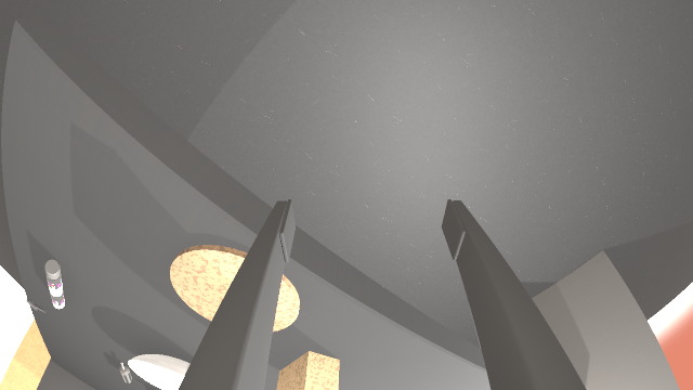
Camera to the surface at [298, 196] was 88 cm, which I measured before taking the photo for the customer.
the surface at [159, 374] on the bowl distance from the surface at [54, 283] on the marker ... 13.1 cm
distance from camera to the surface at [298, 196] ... 88 cm
